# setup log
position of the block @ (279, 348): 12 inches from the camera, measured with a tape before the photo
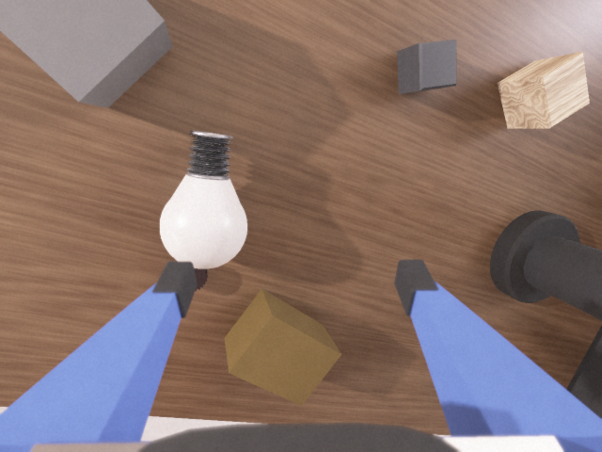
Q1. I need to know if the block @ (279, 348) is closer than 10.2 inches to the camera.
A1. No

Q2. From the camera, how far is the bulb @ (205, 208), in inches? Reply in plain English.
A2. In camera coordinates, the bulb @ (205, 208) has a depth of 9.7 inches.

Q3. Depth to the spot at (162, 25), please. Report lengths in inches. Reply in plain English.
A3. The scene depth at the spot at (162, 25) is 8.1 inches.

